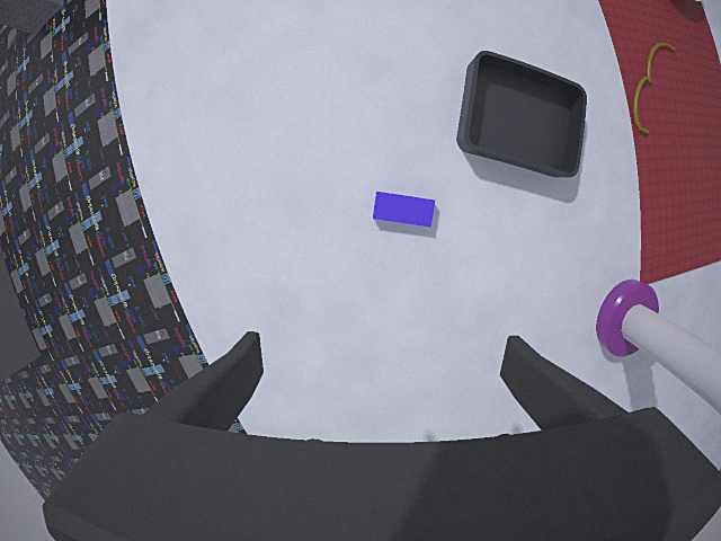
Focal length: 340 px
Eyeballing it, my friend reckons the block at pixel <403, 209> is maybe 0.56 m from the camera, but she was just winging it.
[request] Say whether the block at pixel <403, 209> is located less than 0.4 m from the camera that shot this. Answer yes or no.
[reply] Yes
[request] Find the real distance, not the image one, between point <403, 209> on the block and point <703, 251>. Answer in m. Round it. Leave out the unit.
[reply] 0.42
